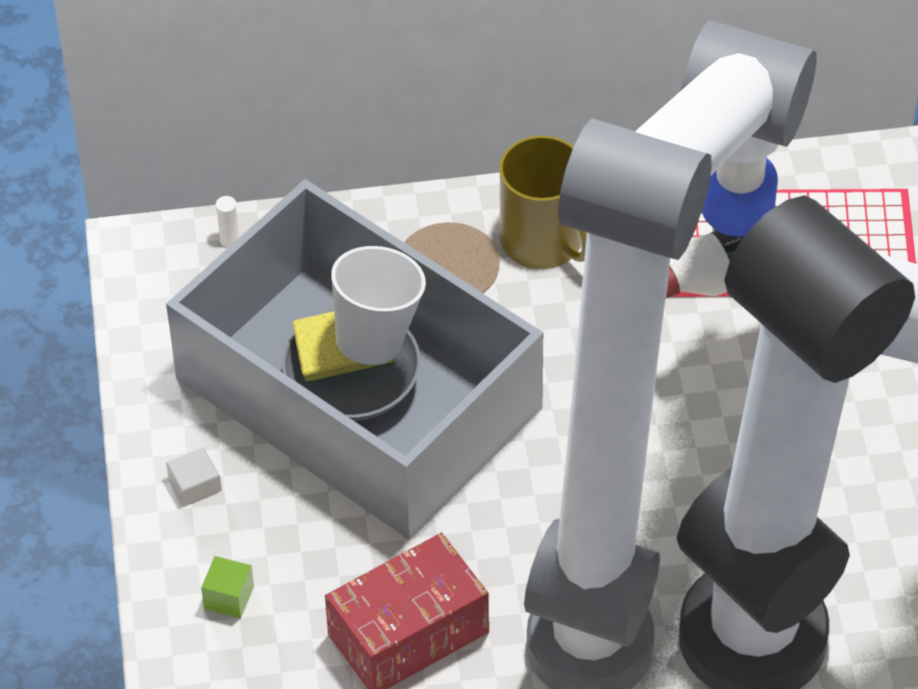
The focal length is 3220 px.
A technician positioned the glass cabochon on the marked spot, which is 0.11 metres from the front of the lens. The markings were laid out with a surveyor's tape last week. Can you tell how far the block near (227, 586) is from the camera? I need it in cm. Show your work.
True size ≈ 4.6 cm
Edge pixels: (203, 580), (251, 593)
Size in pixels = sqrt((251 - 203)^2 + (593 - 580)^2) = 50 px
Depth = focal length * true size / size in pixels = 3220 * 4.6 / 50 = 296.2 cm
